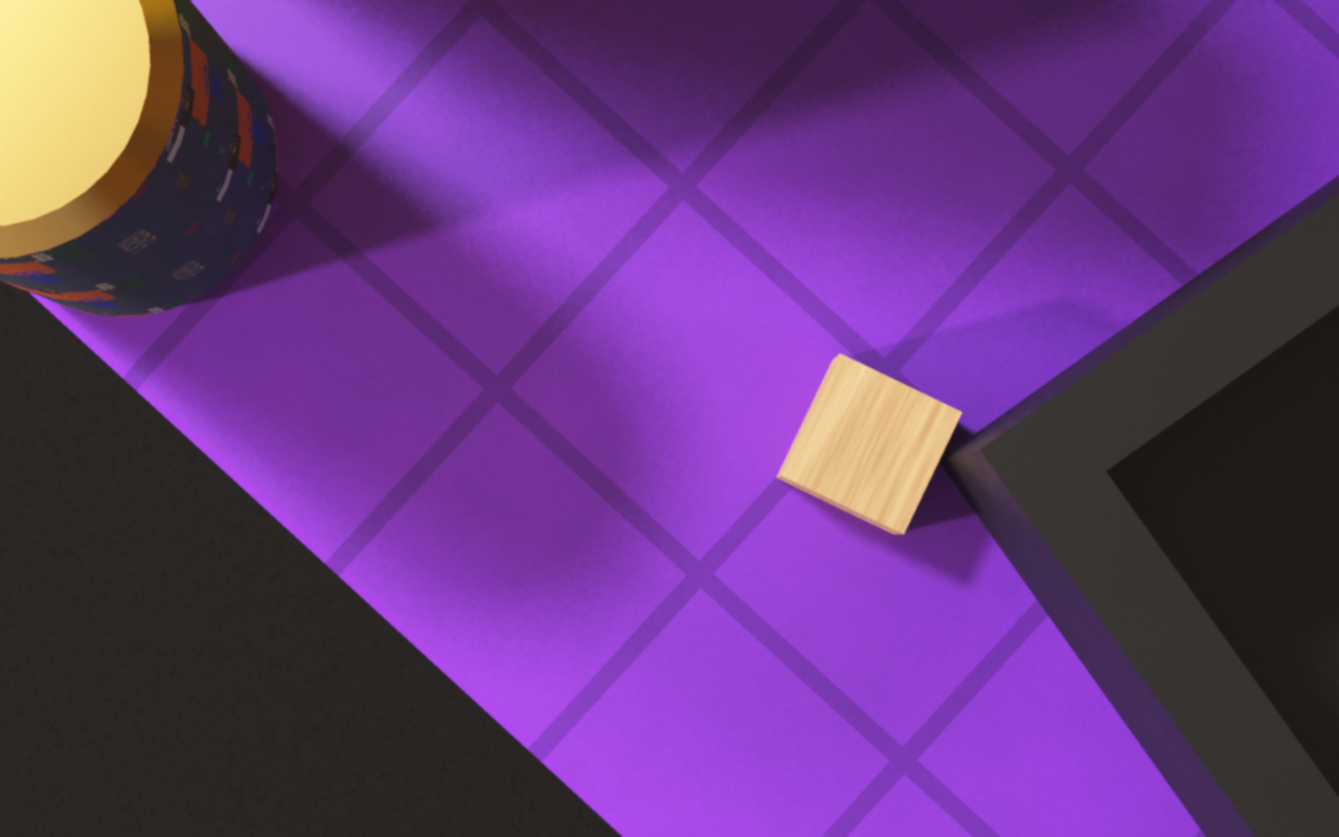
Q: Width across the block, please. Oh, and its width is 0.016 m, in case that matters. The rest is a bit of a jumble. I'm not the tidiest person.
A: 0.016 m
